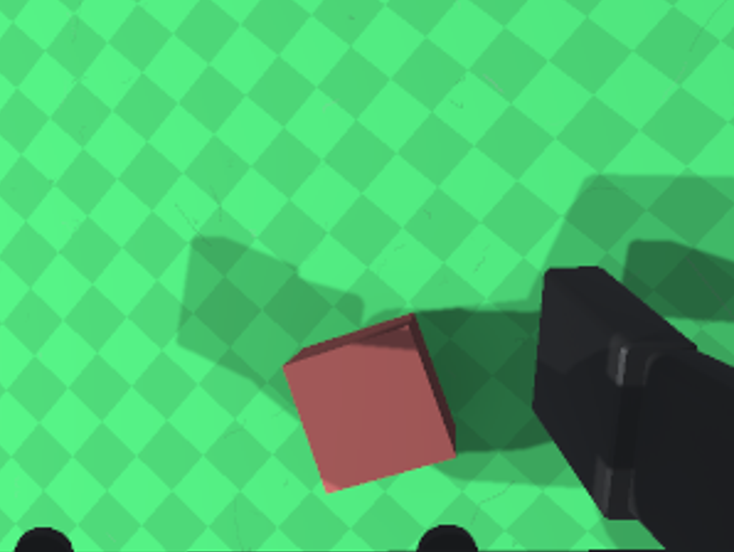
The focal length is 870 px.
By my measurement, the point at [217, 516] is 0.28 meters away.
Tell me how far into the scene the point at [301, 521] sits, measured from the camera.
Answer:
0.278 meters
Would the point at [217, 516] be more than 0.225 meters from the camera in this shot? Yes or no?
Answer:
Yes
